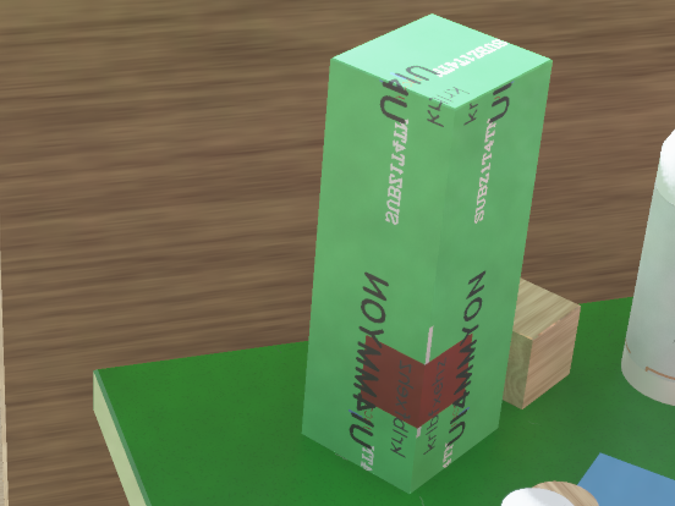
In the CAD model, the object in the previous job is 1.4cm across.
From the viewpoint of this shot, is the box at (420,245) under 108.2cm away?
yep
